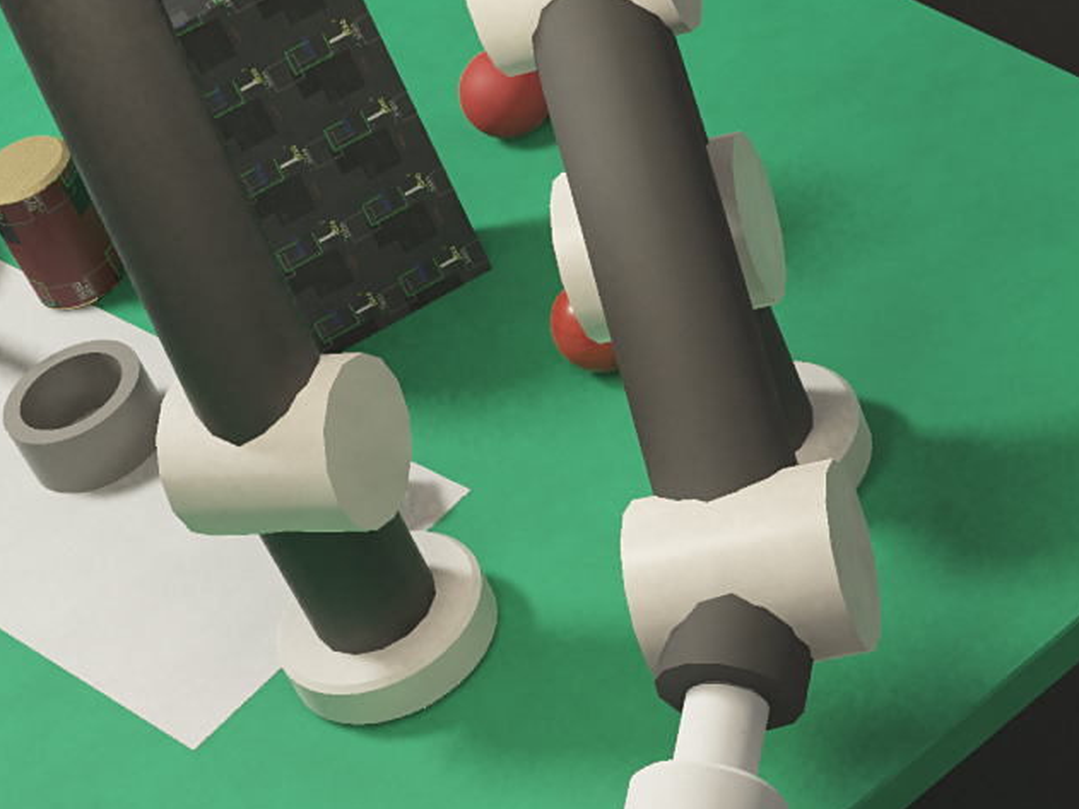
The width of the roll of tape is 0.1 m.
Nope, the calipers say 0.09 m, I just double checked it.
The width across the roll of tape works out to 0.09 m.
